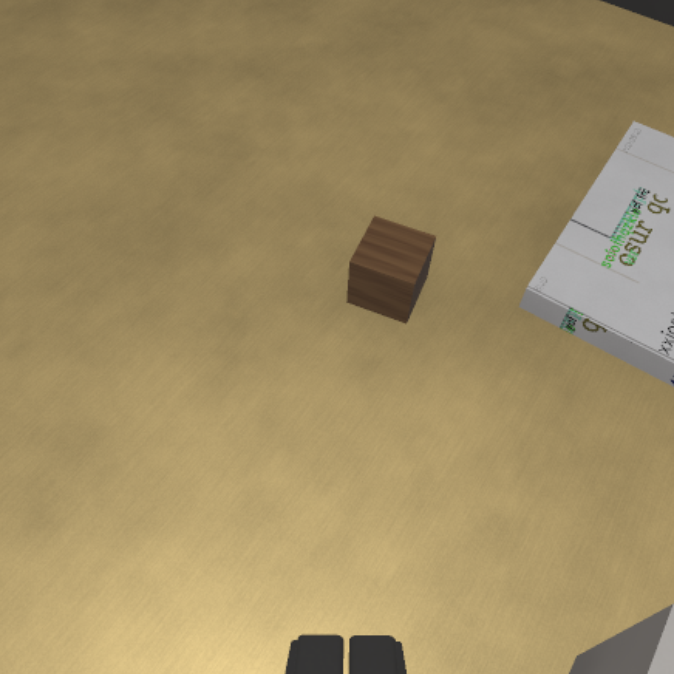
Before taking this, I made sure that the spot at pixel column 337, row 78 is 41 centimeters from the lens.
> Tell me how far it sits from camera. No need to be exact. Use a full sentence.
Relative to the camera, the spot at pixel column 337, row 78 sits at a depth of 41 centimeters.
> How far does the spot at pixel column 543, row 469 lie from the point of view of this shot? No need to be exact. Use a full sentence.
The z-distance from the camera to the spot at pixel column 543, row 469 is 27 centimeters.
